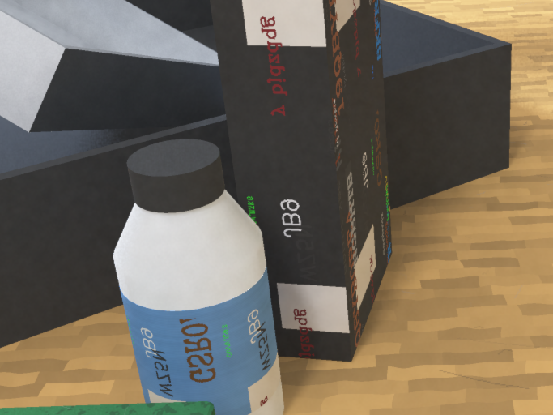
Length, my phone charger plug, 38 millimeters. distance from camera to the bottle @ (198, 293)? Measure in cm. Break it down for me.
Real size ≈ 9.1 cm
Opposite edges: (173, 139), (209, 401)
Size in the image = √((209 - 173)² + (401 - 139)²) = 264 px
Focal length ≈ 910 px
Distance from the camera = focal length · real size / size in the image = 910 · 9.1 / 264 = 31.4 cm
